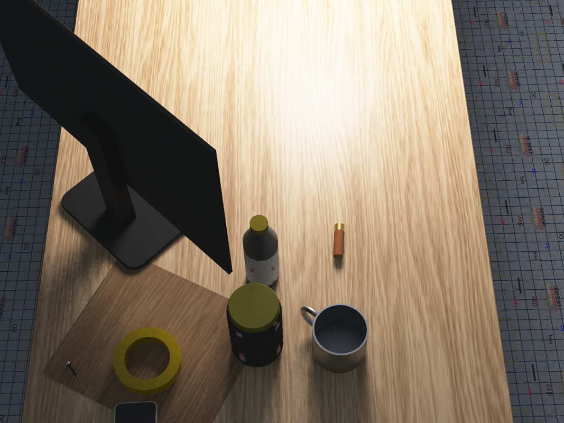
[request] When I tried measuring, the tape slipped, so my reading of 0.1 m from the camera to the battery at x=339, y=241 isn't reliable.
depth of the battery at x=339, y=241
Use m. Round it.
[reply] 1.7 m.
